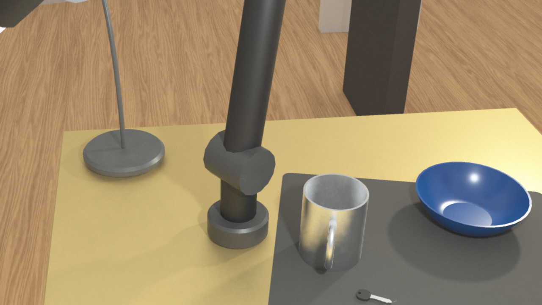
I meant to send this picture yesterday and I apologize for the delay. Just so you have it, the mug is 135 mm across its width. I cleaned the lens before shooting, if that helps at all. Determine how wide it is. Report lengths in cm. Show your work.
Real size ≈ 13.5 cm (your figure)
There's nothing to calculate: the width is 13.5 cm.
